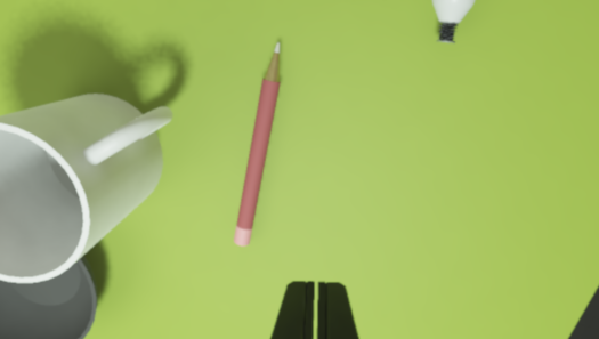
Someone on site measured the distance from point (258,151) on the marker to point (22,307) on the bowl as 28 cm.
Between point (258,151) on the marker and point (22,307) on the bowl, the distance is 28 cm.
